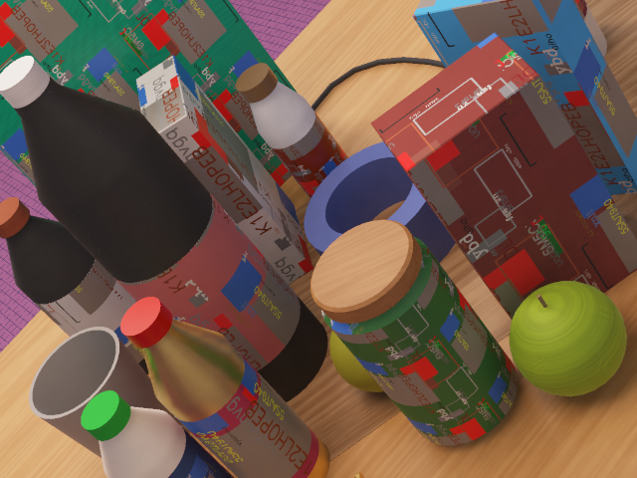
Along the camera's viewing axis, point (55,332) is 1.21 m out.
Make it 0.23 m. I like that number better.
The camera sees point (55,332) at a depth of 1.21 m.
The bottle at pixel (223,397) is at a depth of 0.85 m.
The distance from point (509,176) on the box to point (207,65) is 0.36 m.
